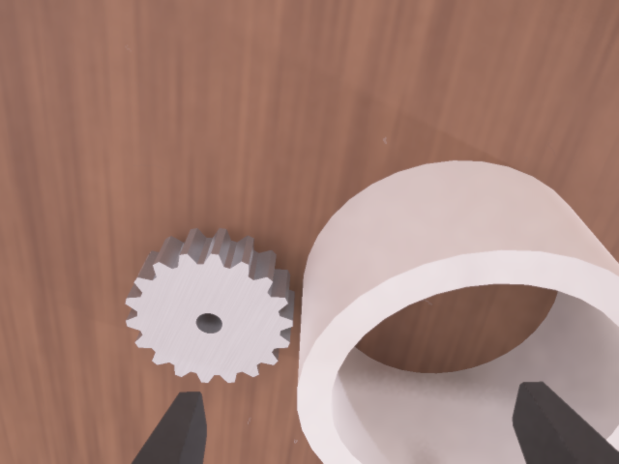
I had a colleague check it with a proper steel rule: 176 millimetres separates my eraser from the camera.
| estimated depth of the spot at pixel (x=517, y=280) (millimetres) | 116 |
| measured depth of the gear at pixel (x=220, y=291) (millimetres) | 161 |
